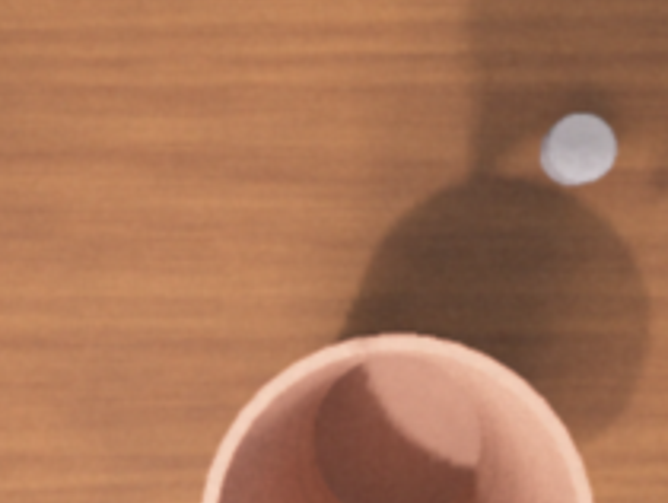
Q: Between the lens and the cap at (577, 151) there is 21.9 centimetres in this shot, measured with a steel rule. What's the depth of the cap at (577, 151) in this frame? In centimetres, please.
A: It's 21.9 cm, as stated.
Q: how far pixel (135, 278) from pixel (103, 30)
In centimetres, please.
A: Straight line: 6.9 cm.
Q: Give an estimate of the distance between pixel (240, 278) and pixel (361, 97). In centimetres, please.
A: It comes to 6 cm.
